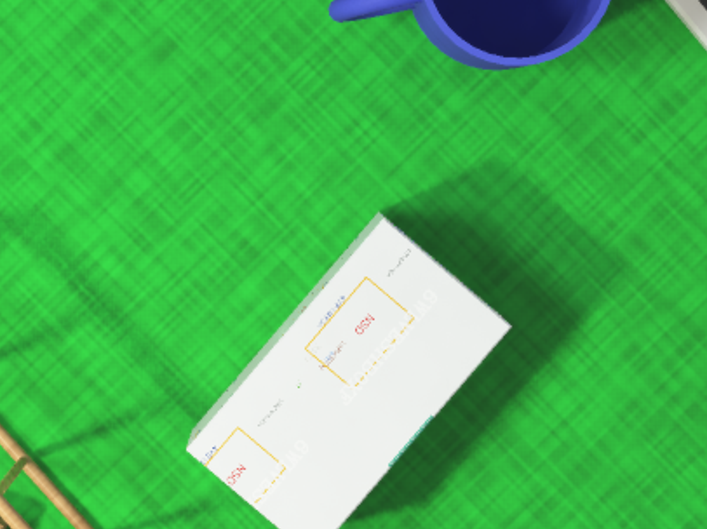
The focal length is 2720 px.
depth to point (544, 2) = 1.186 m
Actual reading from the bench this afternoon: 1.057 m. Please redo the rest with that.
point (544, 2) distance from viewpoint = 1.057 m
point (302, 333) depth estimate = 1 m
